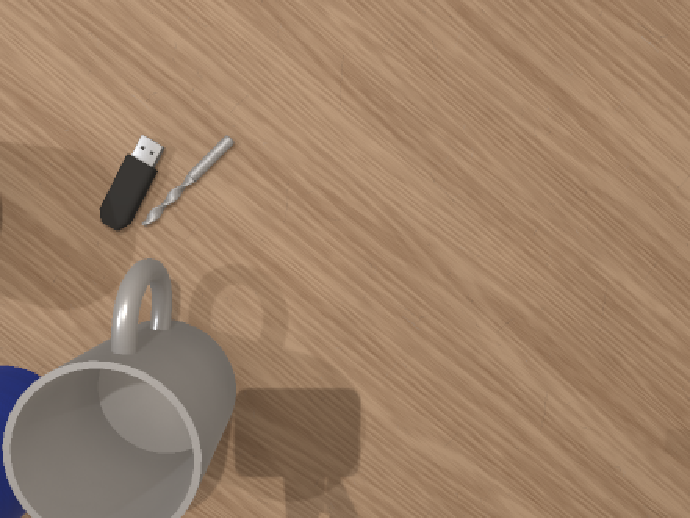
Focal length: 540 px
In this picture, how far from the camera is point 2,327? Seen from the camera, point 2,327 lies at a depth of 280 mm.
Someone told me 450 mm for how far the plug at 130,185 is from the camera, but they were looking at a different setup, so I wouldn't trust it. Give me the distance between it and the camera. The depth of the plug at 130,185 is 269 mm.
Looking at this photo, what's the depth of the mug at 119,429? The scene depth at the mug at 119,429 is 283 mm.
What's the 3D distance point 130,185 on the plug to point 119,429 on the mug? The direct distance between point 130,185 on the plug and point 119,429 on the mug works out to 133 mm.
